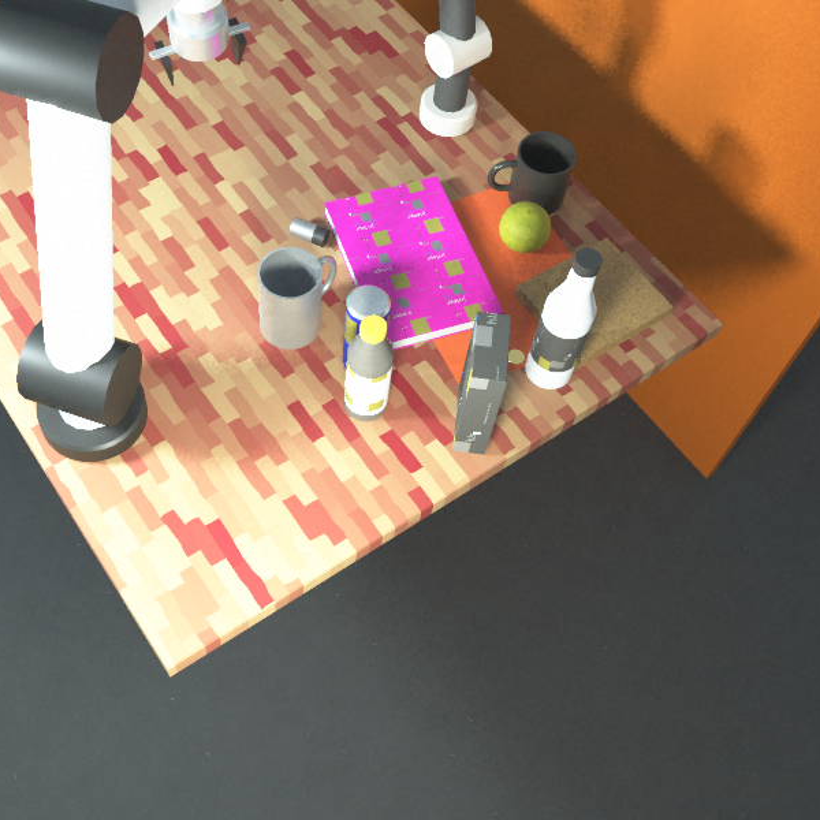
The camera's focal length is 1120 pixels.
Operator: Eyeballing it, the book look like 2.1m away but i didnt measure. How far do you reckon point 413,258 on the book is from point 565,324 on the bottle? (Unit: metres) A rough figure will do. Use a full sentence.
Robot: As the crow flies, point 413,258 on the book to point 565,324 on the bottle is 0.3m.
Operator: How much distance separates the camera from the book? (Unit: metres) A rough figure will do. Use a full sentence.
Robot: The distance between the lens and the book is 1.5m.
